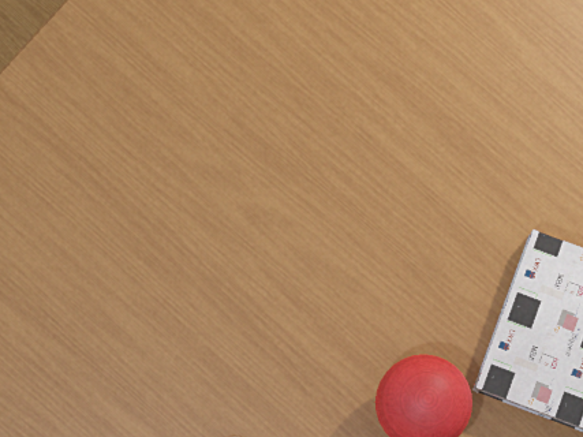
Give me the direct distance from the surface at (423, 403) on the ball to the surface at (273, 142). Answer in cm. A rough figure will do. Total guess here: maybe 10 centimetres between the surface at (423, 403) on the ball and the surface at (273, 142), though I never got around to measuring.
23
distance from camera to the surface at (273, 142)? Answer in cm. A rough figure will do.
204
